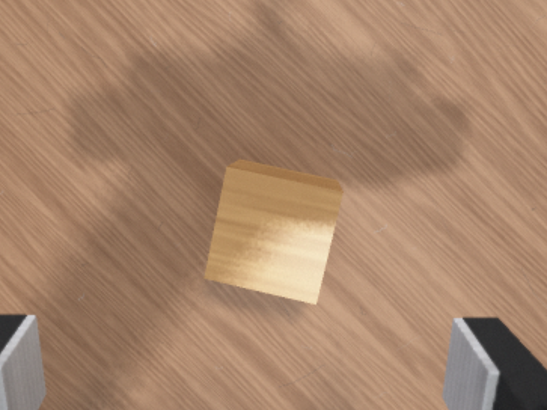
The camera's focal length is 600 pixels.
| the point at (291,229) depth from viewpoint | 28 centimeters |
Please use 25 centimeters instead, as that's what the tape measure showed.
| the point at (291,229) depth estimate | 25 centimeters |
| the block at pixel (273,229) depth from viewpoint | 25 centimeters |
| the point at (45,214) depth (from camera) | 31 centimeters |
